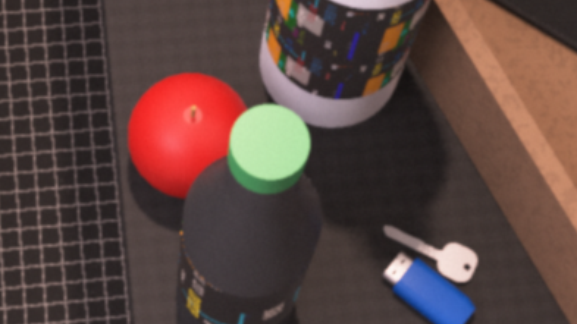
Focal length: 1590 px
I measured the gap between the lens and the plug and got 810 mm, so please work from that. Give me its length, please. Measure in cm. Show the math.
Depth = 81.0 cm (as stated)
Endpoints: (392, 264), (464, 320)
Apparent size = √((464 - 392)² + (320 - 264)²) = 91 px
True size = depth · apparent size / focal length = 81.0 · 91 / 1590 = 4.6 cm
